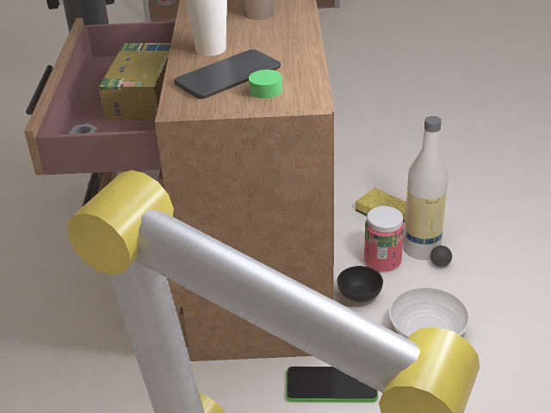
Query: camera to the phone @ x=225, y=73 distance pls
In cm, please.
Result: approximately 121cm
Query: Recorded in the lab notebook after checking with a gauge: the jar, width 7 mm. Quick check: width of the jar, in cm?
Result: Roughly 7cm. The 7 mm figure must have the wrong number or unit.
